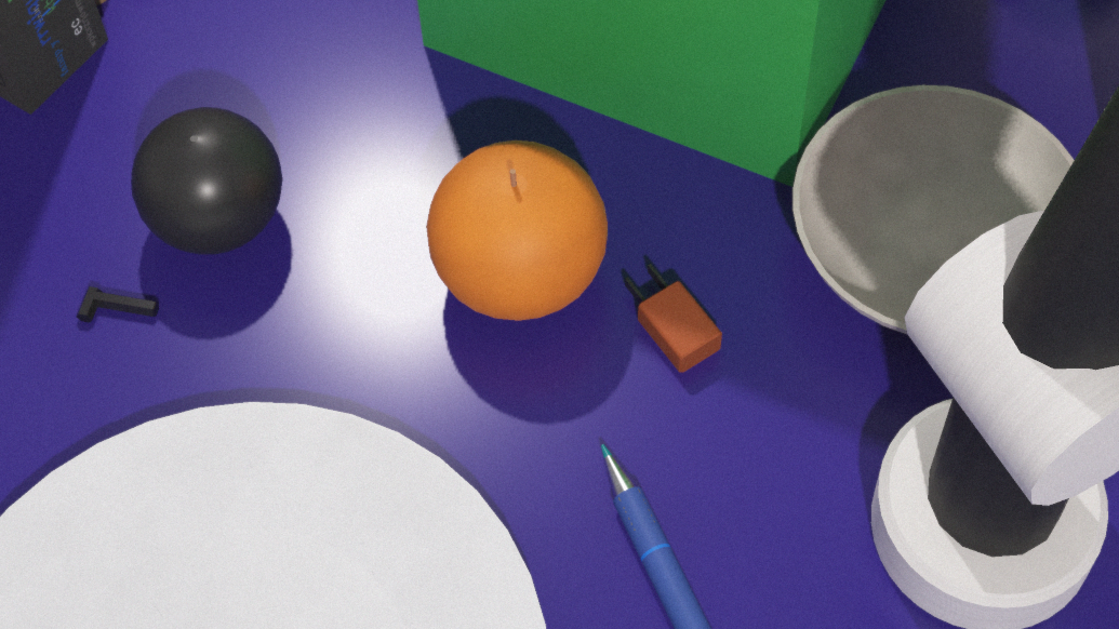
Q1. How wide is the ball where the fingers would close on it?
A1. Just about 65 millimeters.

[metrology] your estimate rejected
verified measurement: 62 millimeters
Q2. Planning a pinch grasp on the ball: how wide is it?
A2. 62 millimeters wide.

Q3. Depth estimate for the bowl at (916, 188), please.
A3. 857 millimeters from the camera.

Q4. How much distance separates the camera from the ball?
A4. That's 789 millimeters.

